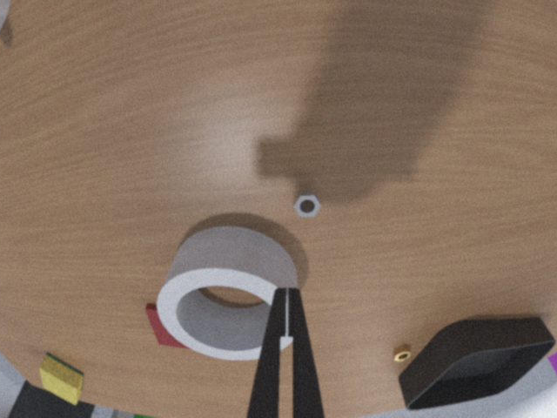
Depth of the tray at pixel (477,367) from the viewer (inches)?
around 13.6 in

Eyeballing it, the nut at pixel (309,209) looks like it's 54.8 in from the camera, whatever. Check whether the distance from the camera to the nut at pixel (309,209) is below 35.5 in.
yes

